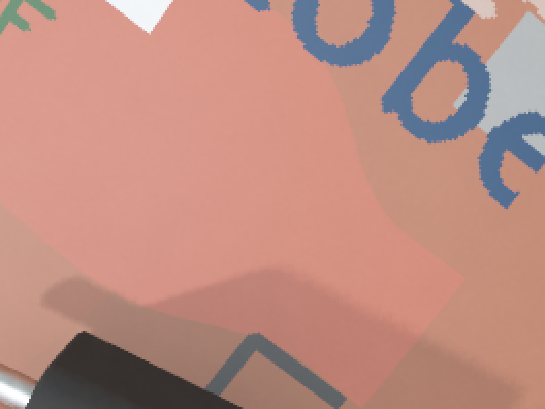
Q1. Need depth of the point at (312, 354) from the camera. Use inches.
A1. 4.8 in

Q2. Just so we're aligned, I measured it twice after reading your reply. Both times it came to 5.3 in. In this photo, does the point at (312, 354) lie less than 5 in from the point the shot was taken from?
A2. no

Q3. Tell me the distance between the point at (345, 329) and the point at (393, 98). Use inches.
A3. 1.4 in

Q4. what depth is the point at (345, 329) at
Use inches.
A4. 5.3 in

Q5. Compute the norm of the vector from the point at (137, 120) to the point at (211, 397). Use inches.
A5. 1.7 in

